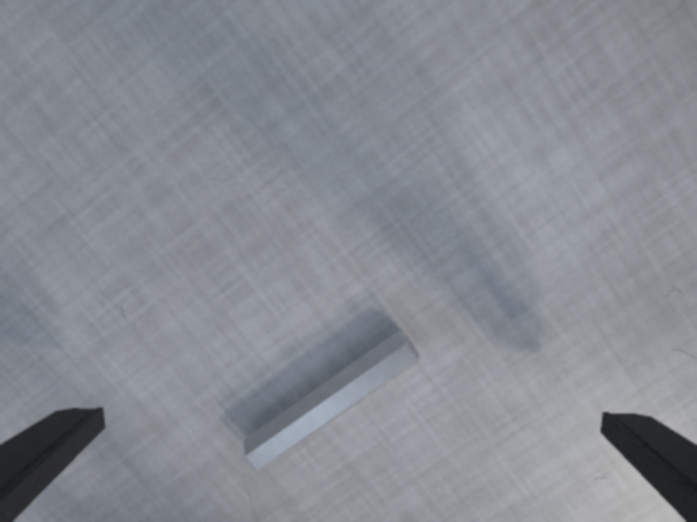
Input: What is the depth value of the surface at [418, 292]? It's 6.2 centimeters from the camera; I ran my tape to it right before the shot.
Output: 6.2 centimeters
